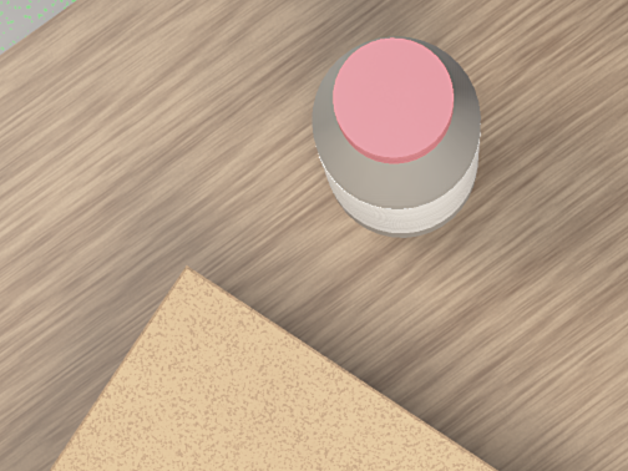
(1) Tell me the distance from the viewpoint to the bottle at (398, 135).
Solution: Somewhere near 72 centimeters.
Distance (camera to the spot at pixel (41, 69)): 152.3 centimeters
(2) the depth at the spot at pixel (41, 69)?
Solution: From what you told me, 152.3 centimeters.
